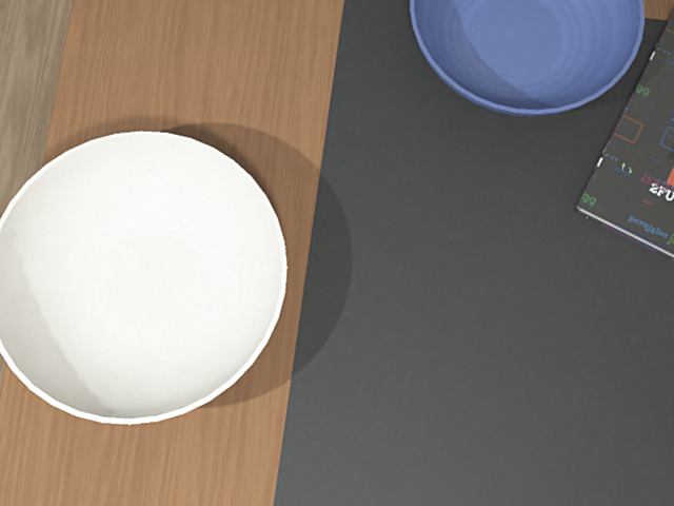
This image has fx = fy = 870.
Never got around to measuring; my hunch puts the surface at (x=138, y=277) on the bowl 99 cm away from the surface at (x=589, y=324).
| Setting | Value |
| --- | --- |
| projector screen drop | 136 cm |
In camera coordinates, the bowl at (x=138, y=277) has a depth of 60 cm.
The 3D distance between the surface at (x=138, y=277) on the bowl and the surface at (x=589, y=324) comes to 31 cm.
